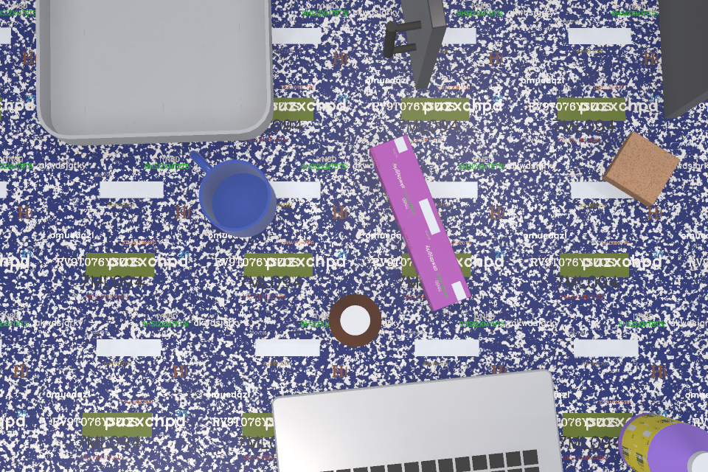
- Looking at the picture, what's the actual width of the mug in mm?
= 84
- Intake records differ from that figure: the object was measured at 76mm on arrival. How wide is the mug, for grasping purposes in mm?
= 76
